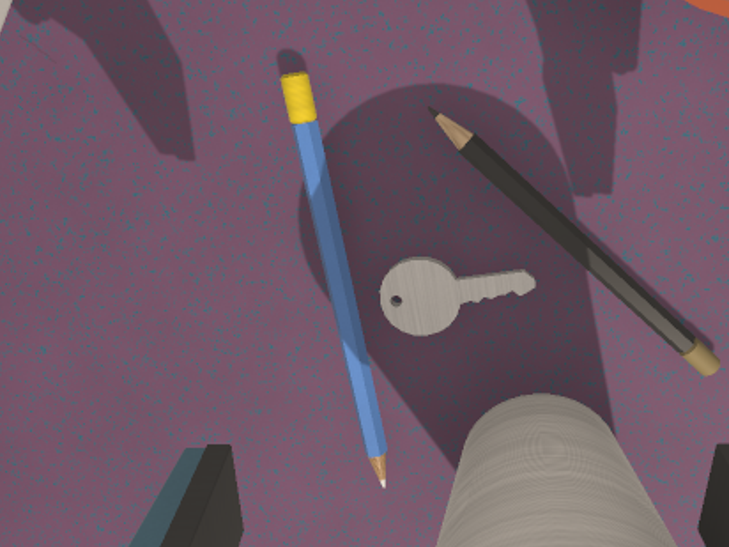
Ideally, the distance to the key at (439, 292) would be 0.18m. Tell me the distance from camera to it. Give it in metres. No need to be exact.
0.22

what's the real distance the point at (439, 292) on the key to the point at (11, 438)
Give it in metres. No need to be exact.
0.18

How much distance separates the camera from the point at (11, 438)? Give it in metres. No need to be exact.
0.27

